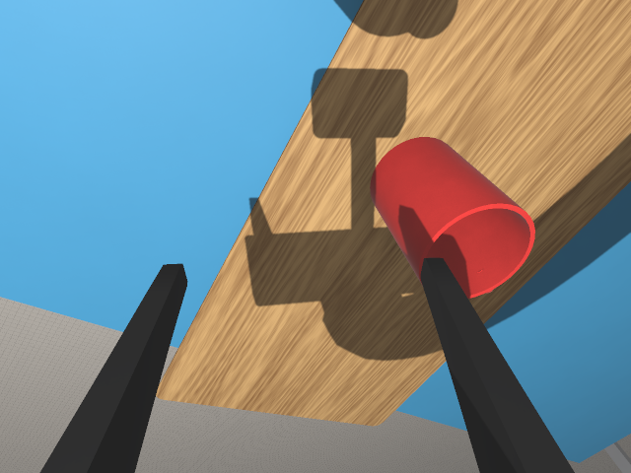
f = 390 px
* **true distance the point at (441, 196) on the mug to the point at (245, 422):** 186.3cm.
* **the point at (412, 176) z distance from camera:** 25.5cm.
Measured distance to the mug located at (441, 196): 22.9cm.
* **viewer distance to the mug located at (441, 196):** 22.9cm.
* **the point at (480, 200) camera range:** 21.6cm.
